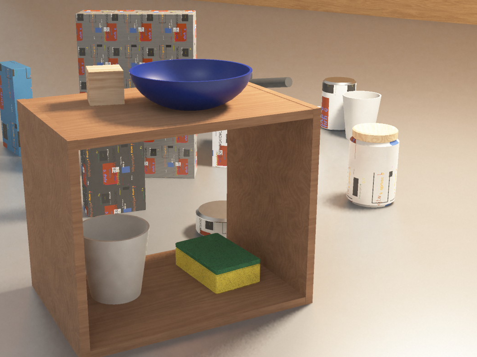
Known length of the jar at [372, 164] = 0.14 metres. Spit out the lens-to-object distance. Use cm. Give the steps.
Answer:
True span = 14.0 cm (as stated)
Opposite edges: (370, 207), (375, 123)
Span in the image = sqrt((375 - 370)**2 + (207 - 123)**2) = 84 px
Focal length ~ 770 px
Depth = focal length * true span / span in the image = 770 * 14.0 / 84 = 128.3 cm
